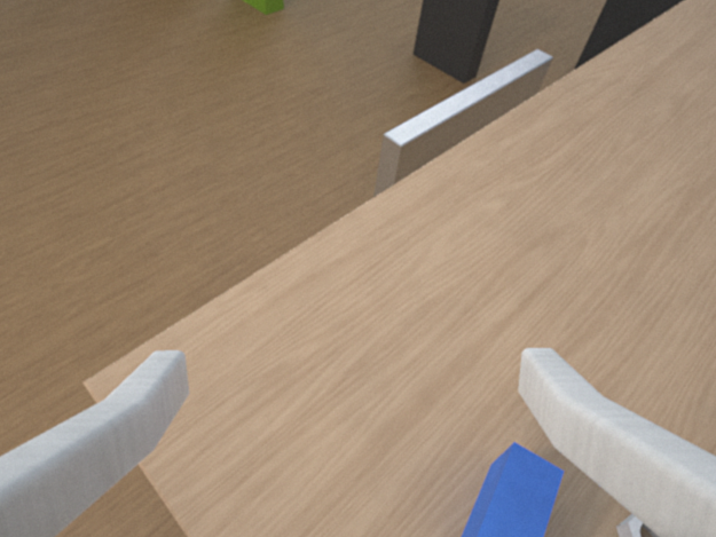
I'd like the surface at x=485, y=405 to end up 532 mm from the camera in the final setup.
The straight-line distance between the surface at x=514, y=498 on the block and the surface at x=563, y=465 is 74 mm.
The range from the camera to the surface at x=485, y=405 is 325 mm.
